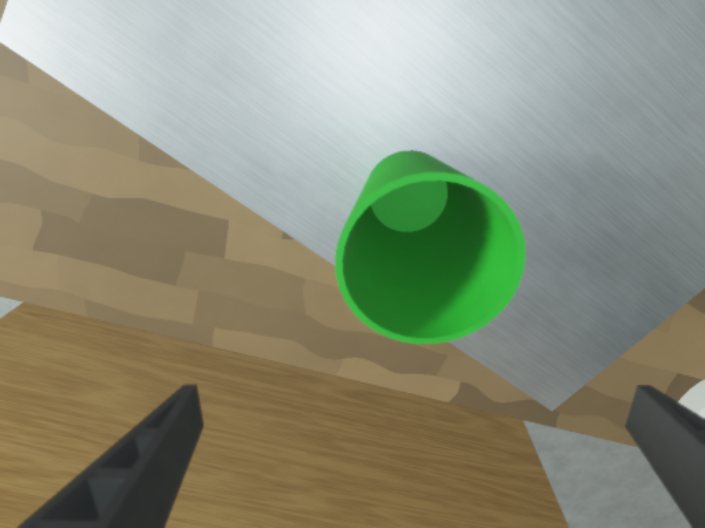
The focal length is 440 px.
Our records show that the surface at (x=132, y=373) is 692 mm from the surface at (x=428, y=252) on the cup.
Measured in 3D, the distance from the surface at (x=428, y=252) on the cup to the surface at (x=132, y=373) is 692 mm.
